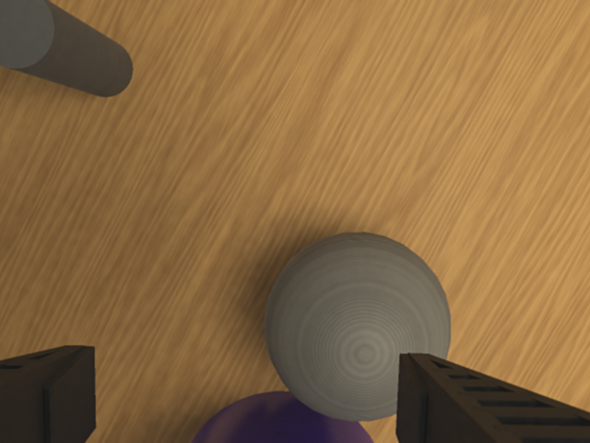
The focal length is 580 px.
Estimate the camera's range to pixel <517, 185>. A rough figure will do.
In camera coordinates, pixel <517, 185> has a depth of 23 cm.

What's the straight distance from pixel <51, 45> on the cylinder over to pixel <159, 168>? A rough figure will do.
As the crow flies, pixel <51, 45> on the cylinder to pixel <159, 168> is 8 cm.

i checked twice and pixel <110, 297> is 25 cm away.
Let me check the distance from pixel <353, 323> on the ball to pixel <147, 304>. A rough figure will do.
The segment joining pixel <353, 323> on the ball and pixel <147, 304> has a length of 11 cm.

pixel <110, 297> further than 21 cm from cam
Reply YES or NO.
YES

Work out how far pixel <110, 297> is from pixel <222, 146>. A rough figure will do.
Measured point to point, pixel <110, 297> and pixel <222, 146> are 8 cm apart.

